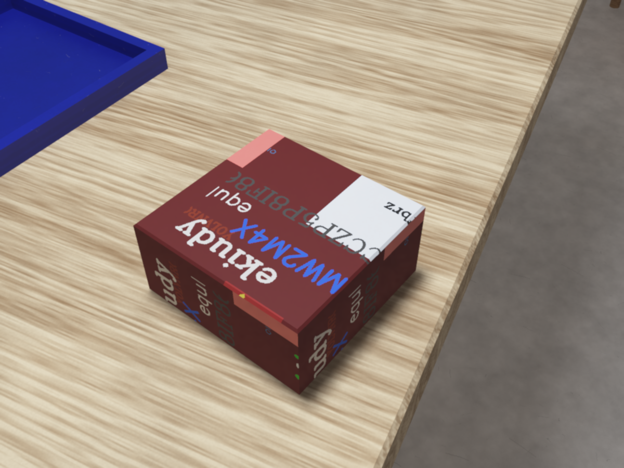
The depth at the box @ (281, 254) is 211 mm.
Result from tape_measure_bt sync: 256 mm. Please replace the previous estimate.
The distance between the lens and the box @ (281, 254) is 256 mm.
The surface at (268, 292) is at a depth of 243 mm.
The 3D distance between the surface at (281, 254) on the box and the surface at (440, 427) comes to 1105 mm.
